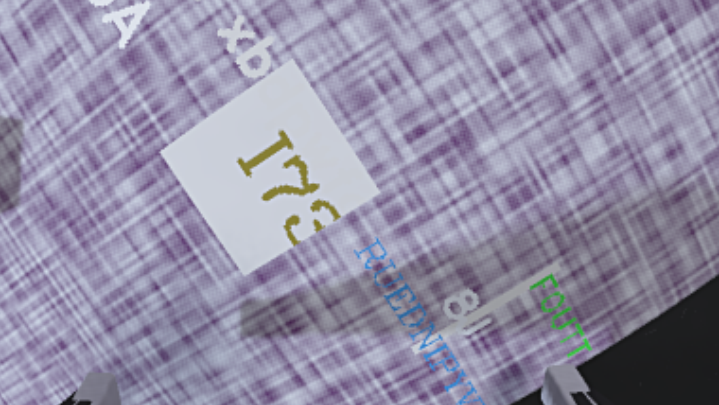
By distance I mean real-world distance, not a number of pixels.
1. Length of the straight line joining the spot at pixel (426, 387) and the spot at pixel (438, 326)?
about 1.9 cm
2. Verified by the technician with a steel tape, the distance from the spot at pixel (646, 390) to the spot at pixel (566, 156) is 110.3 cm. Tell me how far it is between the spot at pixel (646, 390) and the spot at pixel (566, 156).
110.3 cm
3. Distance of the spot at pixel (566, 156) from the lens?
about 15 cm
